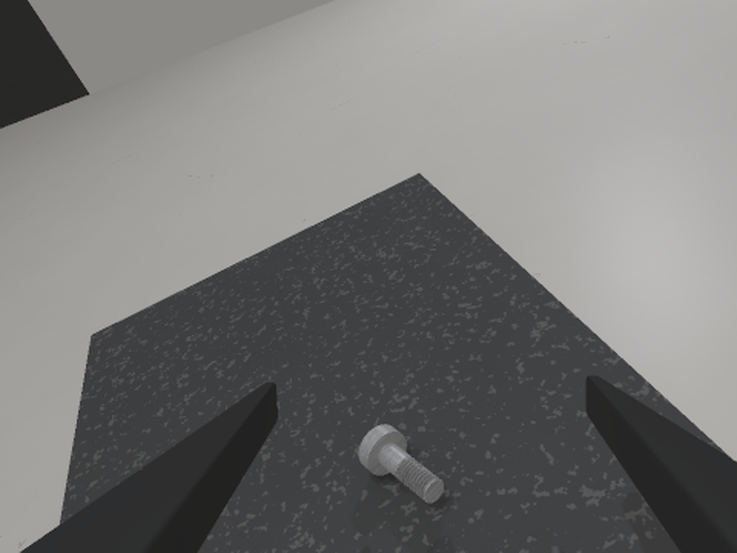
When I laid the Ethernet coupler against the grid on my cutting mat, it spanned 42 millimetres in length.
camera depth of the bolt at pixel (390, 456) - 192 millimetres
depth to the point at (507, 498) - 178 millimetres
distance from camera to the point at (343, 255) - 324 millimetres
